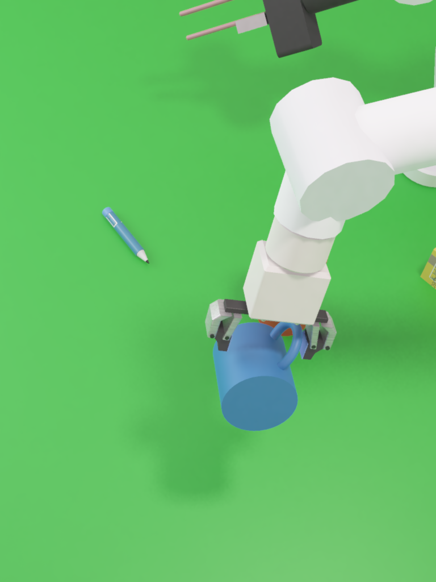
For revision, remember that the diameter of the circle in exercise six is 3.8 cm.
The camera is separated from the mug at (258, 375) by 86.1 cm.
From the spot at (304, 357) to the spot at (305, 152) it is 24.7 cm.
